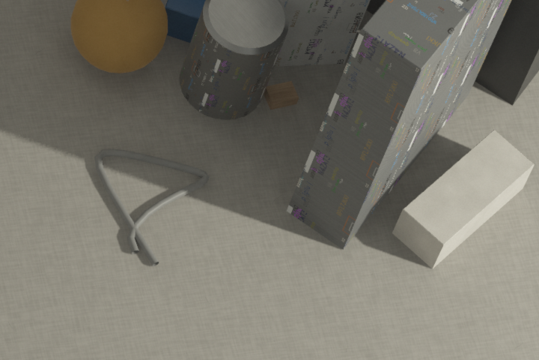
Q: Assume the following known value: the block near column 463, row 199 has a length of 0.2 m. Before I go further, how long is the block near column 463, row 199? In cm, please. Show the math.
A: Actual span ≈ 20.0 cm (from the question)
Answer: 20.0 cm
